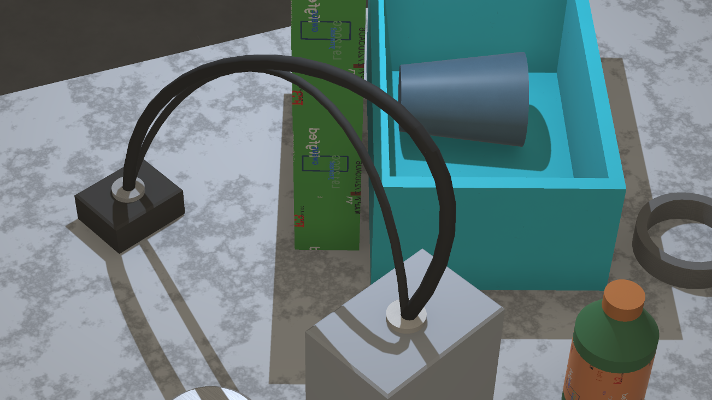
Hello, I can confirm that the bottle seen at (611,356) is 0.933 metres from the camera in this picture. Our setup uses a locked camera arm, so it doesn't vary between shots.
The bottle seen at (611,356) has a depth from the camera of 0.933 metres.
